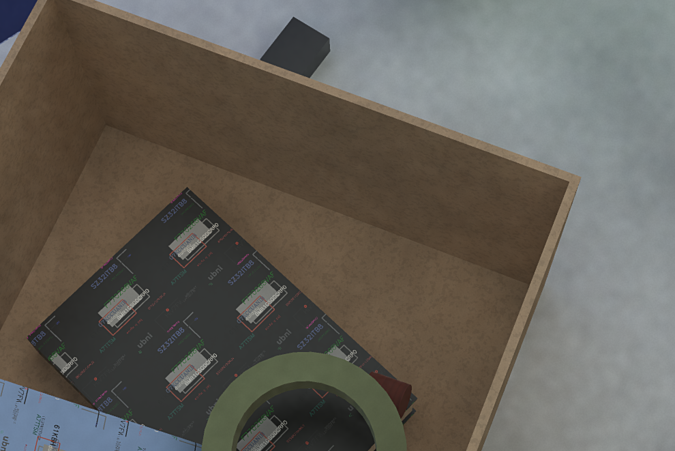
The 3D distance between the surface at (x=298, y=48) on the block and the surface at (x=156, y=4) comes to 10.6 centimetres.
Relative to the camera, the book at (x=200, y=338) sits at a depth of 83.9 centimetres.
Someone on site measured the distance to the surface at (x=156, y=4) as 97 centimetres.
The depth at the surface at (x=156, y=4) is 97 centimetres.
